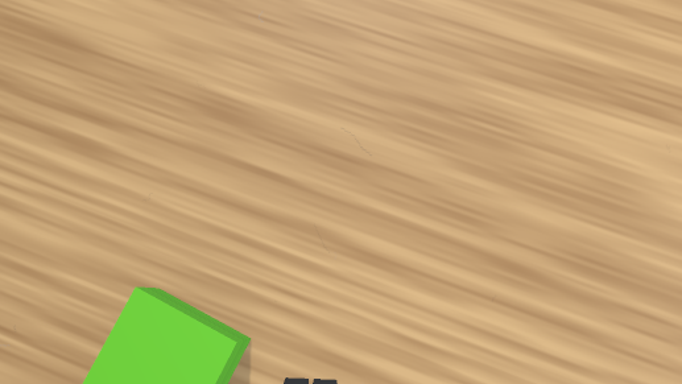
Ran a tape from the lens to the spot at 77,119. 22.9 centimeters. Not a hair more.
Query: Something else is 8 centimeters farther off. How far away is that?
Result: 30.9 centimeters
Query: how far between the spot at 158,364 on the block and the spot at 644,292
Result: 15.3 centimeters
